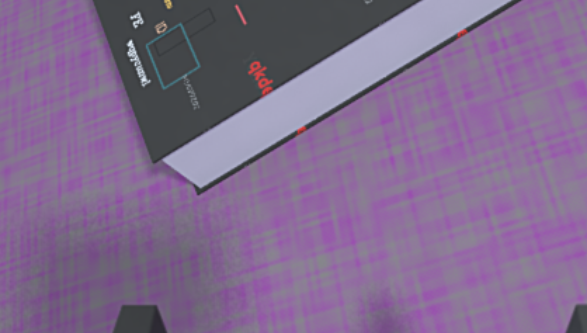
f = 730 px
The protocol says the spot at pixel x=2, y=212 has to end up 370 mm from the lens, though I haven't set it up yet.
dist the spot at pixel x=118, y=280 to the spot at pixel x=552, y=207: 147 mm
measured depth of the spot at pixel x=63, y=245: 271 mm
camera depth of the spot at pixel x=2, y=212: 289 mm
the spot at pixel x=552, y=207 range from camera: 205 mm
